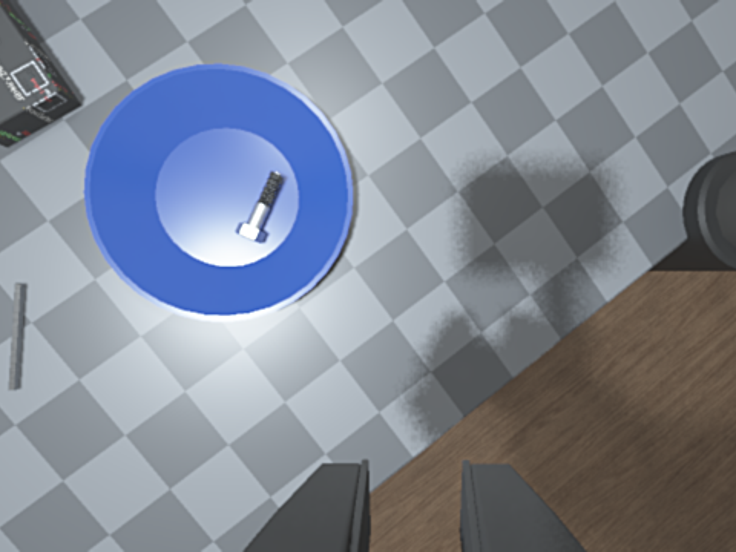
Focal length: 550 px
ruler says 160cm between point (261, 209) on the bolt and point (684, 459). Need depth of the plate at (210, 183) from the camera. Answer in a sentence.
In camera coordinates, the plate at (210, 183) has a depth of 42.2cm.
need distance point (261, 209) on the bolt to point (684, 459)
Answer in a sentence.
Measured point to point, point (261, 209) on the bolt and point (684, 459) are 160cm apart.
